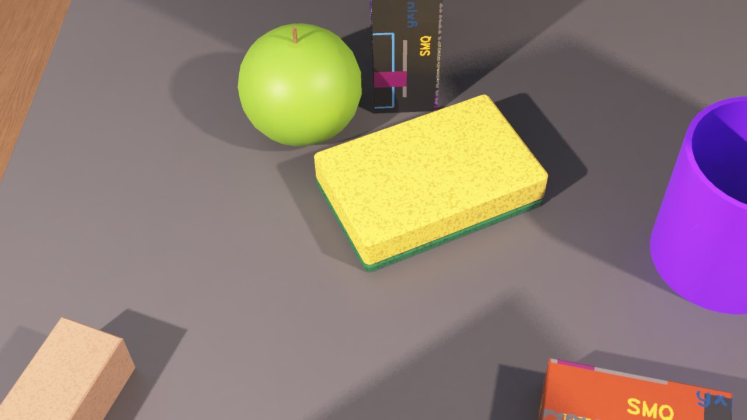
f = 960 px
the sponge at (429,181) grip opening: 0.074 metres
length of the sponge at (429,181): 0.113 metres
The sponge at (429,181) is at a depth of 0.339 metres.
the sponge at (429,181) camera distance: 0.339 metres
